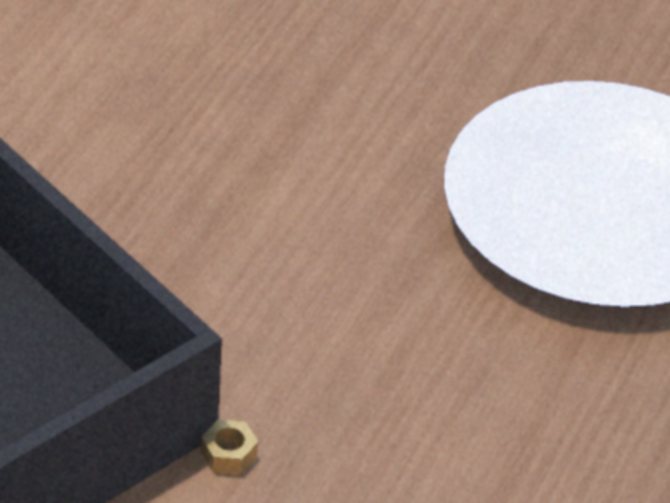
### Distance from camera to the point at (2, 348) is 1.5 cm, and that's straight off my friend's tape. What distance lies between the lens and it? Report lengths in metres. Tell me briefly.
Roughly 1.51 m. The 1.5 cm figure must have the wrong number or unit.

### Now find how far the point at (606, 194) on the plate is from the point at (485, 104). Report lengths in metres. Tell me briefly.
Just about 0.1 m.

